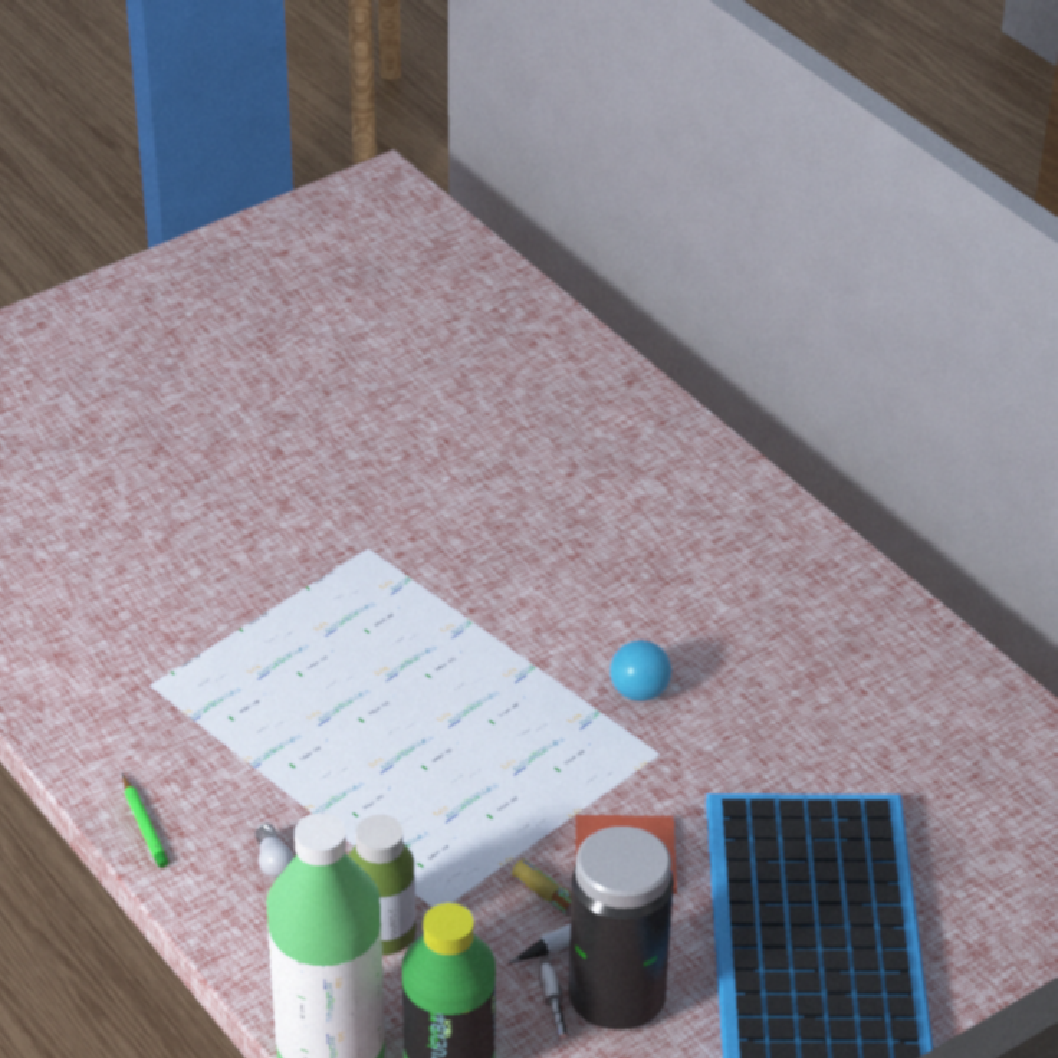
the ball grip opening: 0.04 m
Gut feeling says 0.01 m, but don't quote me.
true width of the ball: 0.04 m
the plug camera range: 1.96 m
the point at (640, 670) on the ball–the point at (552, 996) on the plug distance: 0.28 m
